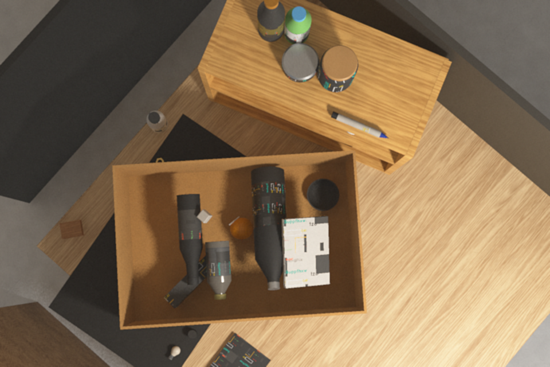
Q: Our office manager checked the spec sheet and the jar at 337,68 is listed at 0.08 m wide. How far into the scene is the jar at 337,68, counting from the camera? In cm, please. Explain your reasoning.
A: Real size ≈ 8.0 cm (your figure)
Edge pixels: (320, 62), (355, 74)
Size in the image = √((355 − 320)² + (74 − 62)²) = 37 px
Focal length ≈ 900 px
Depth = focal length × real size / size in the image = 900 × 8.0 / 37 = 194.6 cm
